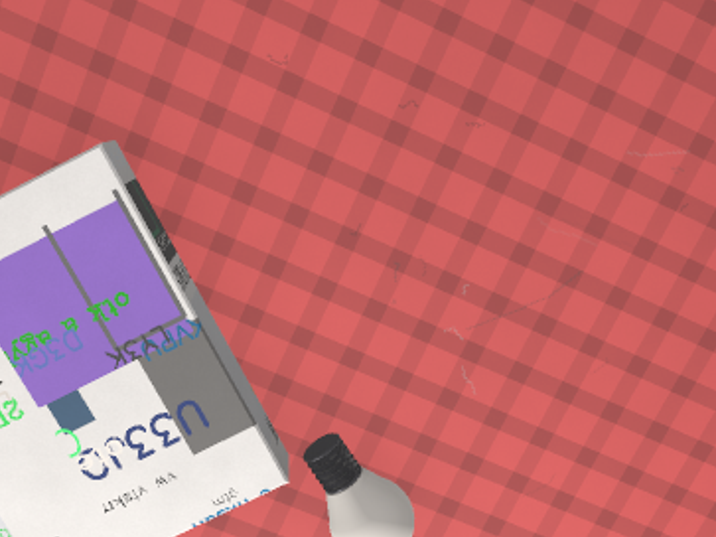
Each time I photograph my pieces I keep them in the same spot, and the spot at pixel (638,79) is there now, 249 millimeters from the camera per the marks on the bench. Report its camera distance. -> 249 millimeters
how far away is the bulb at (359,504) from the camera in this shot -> 244 millimeters
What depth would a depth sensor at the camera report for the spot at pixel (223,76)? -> 238 millimeters
